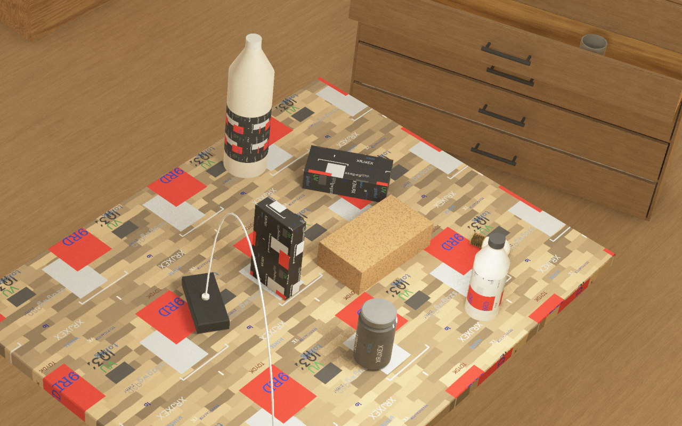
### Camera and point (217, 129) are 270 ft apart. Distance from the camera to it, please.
About 14 ft, going by the photo. Is 270 ft a typo?

